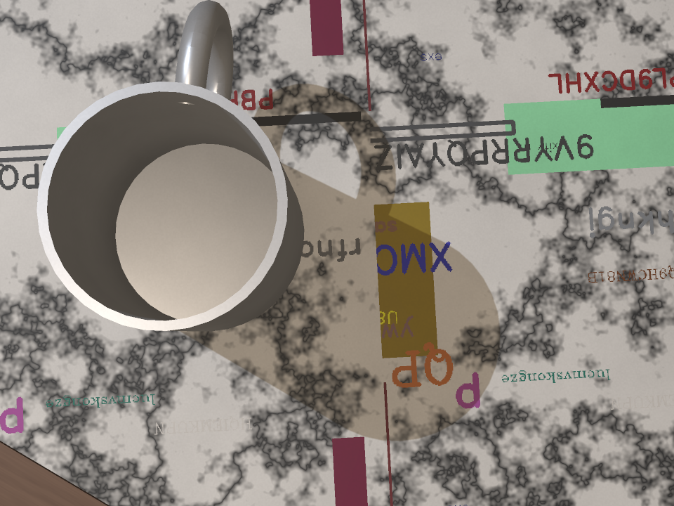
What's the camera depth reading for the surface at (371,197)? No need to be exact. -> About 41cm.
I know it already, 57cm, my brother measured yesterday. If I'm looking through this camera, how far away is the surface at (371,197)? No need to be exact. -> 57cm.
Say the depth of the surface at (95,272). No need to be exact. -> About 49cm.
